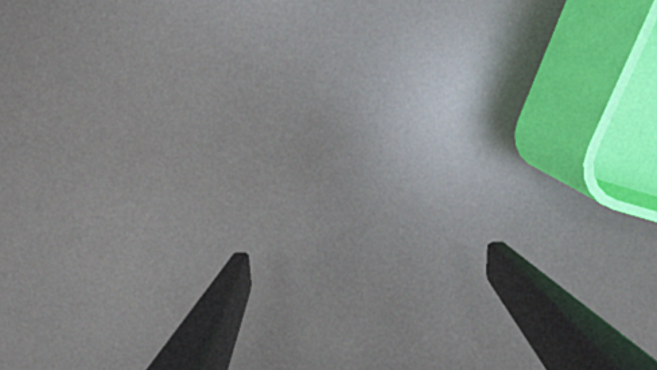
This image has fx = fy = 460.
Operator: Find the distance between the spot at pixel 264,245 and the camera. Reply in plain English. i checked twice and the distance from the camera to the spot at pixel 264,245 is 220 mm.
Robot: Along the camera's viewing axis, the spot at pixel 264,245 is 220 mm out.
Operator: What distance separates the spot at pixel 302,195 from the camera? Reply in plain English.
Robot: The spot at pixel 302,195 is at a depth of 213 mm.
